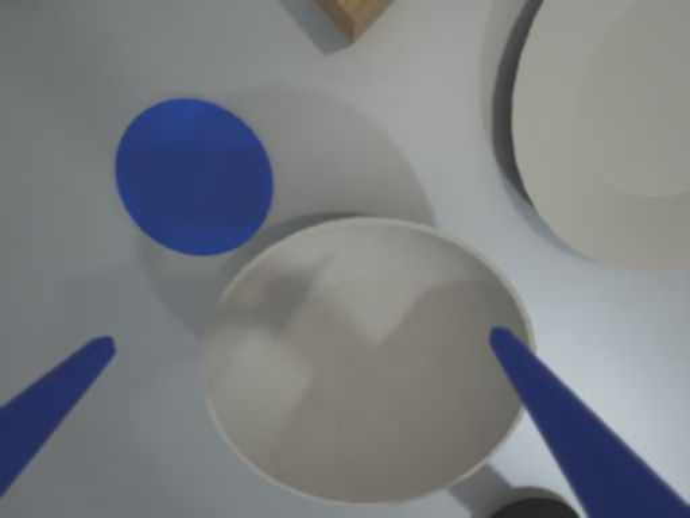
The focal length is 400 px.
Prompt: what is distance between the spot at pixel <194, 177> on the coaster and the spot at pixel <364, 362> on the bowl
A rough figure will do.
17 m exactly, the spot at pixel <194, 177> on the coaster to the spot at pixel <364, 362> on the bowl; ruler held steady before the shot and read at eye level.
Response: That 17 m doesn't fit this picture. I'd estimate 17 centimetres.

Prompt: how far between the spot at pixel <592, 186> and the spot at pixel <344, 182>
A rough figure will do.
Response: 15 centimetres

